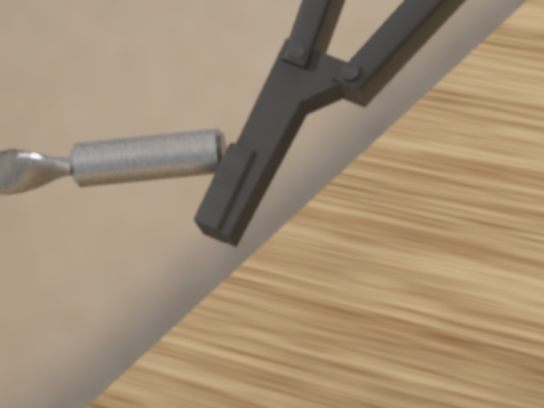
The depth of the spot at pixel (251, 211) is 57.3 cm.
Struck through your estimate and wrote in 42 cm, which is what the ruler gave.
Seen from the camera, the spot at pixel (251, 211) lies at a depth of 42 cm.
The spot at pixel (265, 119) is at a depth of 41.9 cm.
